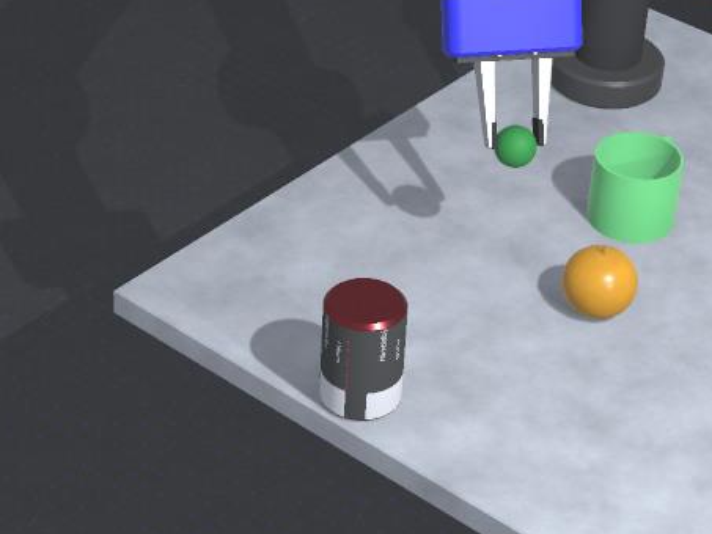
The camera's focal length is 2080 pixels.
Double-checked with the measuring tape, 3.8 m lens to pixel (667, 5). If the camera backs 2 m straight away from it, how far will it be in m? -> 5.8 m.
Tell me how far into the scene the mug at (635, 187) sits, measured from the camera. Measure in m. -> Approx. 2.04 m.
